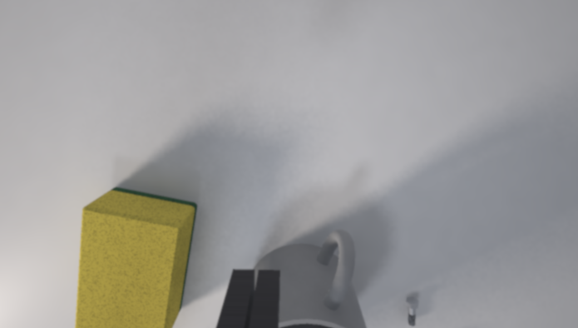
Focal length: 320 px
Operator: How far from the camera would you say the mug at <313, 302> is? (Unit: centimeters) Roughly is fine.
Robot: about 19 cm
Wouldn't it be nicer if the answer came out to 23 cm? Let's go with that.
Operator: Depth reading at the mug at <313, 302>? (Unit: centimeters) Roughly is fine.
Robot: about 19 cm
